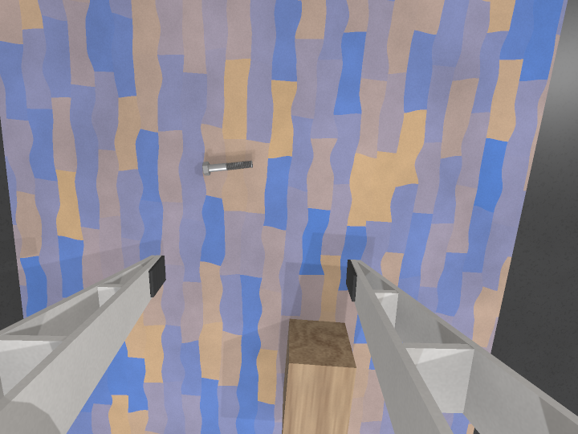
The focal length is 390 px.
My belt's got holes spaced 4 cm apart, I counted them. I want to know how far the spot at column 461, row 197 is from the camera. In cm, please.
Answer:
The spot at column 461, row 197 sits about 26 cm away.
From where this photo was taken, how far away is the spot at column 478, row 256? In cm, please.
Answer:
That's 27 cm.
